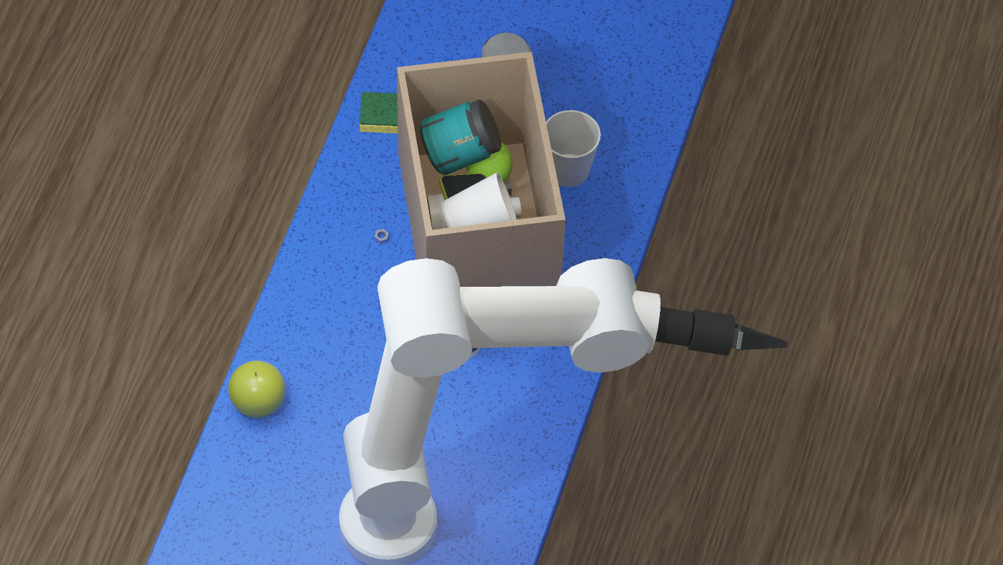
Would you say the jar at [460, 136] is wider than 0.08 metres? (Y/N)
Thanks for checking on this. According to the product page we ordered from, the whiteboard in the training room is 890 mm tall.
Y
